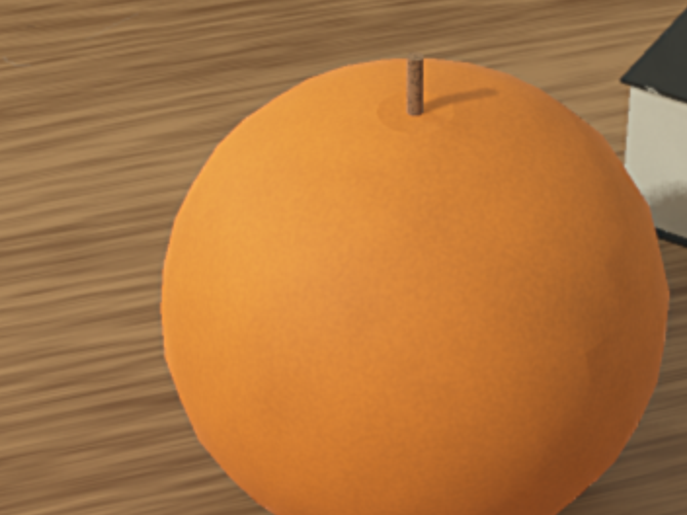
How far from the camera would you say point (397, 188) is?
About 33.2 cm.

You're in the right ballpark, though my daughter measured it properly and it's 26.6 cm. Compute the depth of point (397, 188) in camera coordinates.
26.6 cm.

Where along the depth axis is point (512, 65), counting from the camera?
About 39.6 cm.

